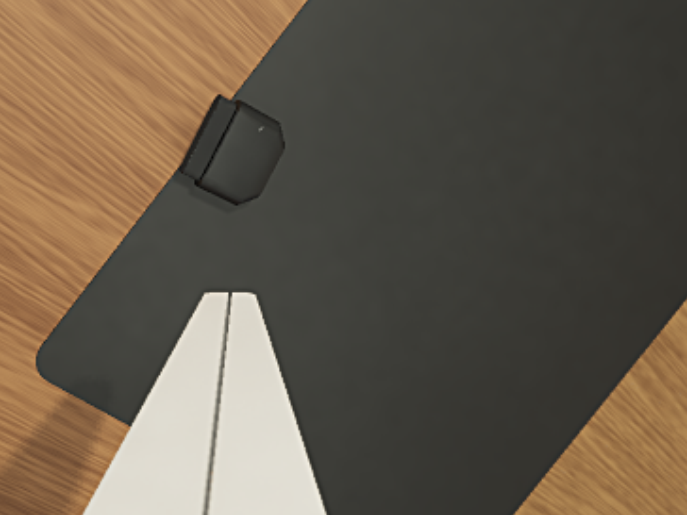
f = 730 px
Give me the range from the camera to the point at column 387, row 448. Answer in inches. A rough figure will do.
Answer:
14
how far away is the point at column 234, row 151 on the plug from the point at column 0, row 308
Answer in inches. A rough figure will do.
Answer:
4
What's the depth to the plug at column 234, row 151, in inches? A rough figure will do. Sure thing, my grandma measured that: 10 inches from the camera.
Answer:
10
